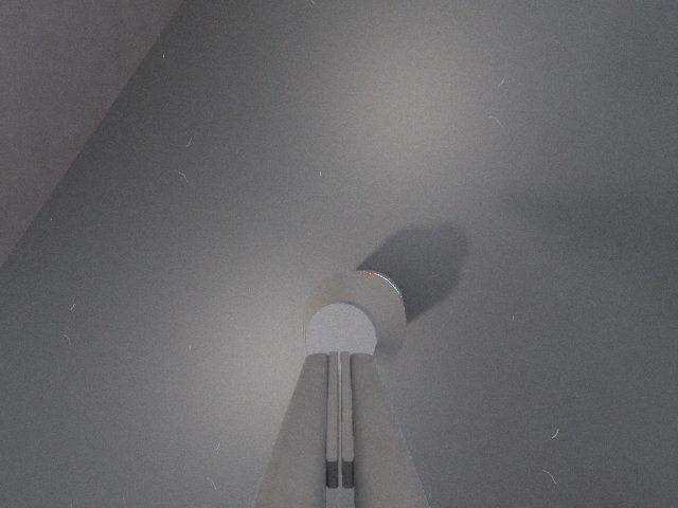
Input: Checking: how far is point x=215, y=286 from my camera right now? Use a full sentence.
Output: The camera sees point x=215, y=286 at a depth of 11.8 inches.
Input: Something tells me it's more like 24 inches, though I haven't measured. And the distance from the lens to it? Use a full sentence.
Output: The distance between the lens and point x=215, y=286 is 11.8 inches.
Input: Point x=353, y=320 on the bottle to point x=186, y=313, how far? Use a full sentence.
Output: From point x=353, y=320 on the bottle to point x=186, y=313 it is 8.2 inches.
